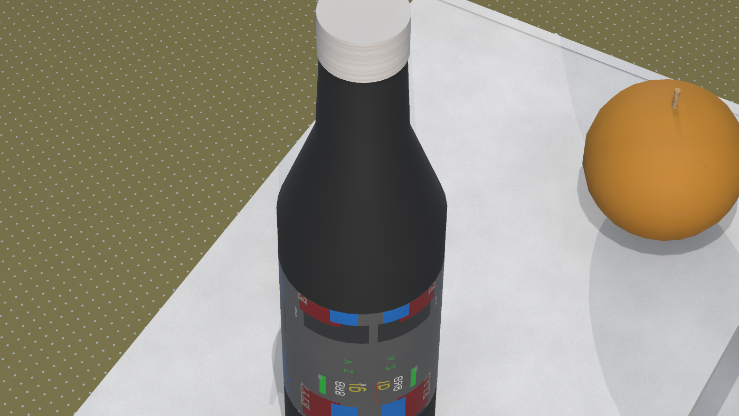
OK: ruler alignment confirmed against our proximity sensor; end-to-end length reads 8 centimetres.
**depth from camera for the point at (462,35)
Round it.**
93 centimetres.

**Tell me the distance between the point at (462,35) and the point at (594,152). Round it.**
14 centimetres.

